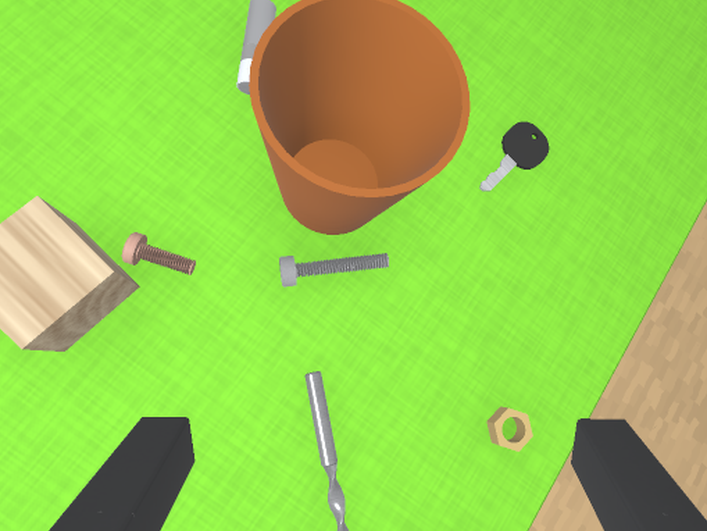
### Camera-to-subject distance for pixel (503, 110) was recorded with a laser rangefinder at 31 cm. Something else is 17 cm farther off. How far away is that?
That comes to 48 cm.

